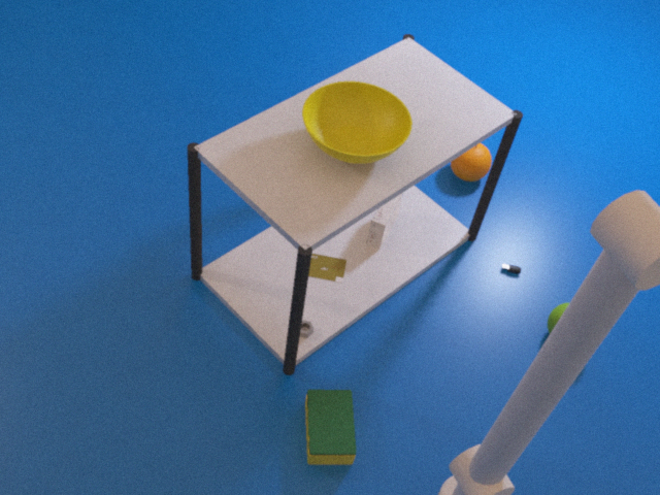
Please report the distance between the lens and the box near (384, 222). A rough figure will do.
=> Roughly 1.5 m.
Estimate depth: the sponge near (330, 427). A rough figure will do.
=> Its depth is about 1.3 m.
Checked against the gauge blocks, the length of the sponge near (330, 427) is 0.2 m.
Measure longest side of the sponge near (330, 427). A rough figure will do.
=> 0.2 m.
